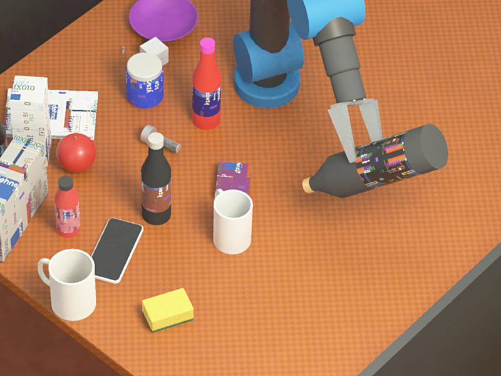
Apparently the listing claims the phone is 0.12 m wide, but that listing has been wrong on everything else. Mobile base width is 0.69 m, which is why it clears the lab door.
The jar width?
0.08 m
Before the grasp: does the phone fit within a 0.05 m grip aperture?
no
